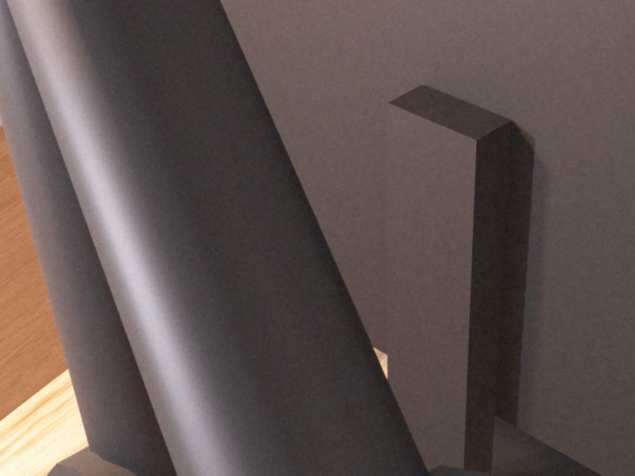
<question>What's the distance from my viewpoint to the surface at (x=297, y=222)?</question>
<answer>Maybe 33.5 cm.</answer>
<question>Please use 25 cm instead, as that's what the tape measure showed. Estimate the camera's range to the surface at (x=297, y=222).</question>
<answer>It's 25 cm away.</answer>
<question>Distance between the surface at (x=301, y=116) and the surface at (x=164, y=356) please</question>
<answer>It comes to 36.2 cm.</answer>
